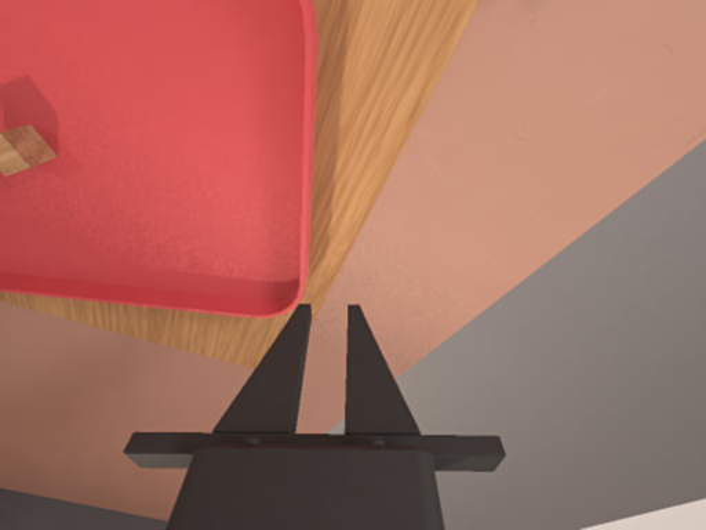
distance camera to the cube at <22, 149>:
16.9 cm
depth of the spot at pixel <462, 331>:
155.6 cm
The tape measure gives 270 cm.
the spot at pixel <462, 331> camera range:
270 cm
